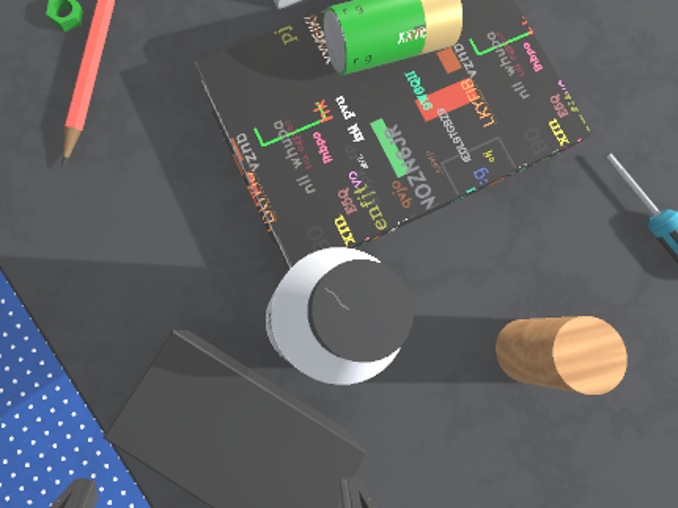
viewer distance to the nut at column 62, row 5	274 millimetres.
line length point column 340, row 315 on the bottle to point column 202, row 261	140 millimetres.
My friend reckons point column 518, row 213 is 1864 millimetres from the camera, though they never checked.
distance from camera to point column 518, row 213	305 millimetres.
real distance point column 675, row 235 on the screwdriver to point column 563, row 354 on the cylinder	118 millimetres.
